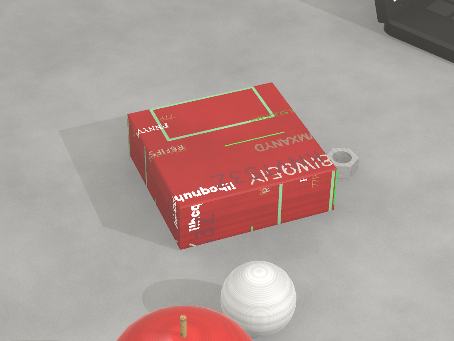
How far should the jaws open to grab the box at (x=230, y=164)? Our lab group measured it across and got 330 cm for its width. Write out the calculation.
330 cm can't be right, so I'll go by the picture.
Depth: about 60.5 cm
Endpoints: (145, 184), (315, 140)
Size in pixels = sqrt((315 - 145)^2 + (184 - 140)^2) = 176 px
Focal length: about 1140 px
Physical size = depth * size in pixels / focal length = 60.5 * 176 / 1140 = 9.3 cm
